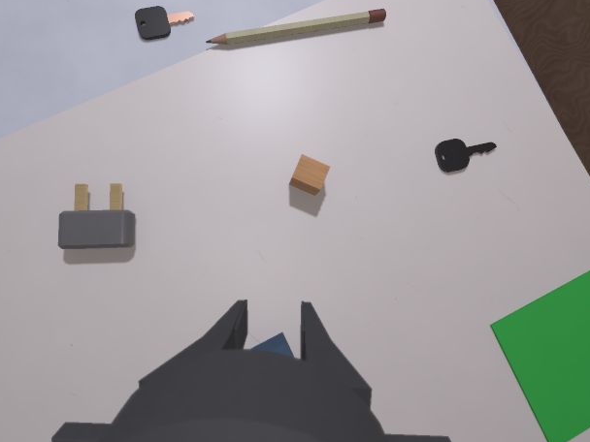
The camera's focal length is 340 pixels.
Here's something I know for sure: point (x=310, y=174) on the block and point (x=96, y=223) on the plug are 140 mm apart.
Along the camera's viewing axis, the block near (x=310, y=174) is 226 mm out.
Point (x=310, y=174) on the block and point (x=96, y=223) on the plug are 140 mm apart.
